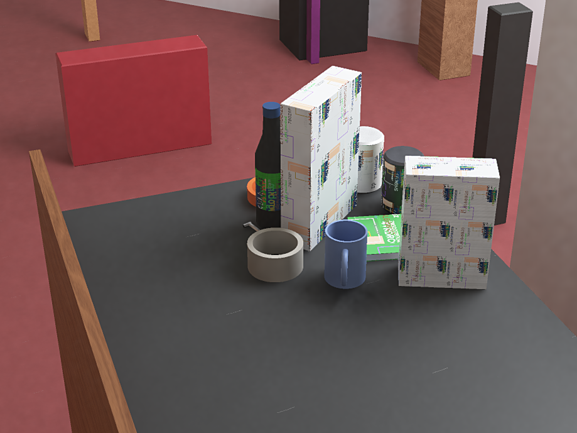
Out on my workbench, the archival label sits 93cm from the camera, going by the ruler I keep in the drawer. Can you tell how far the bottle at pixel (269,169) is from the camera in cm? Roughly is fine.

176

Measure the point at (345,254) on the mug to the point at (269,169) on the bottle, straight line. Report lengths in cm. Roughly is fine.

24

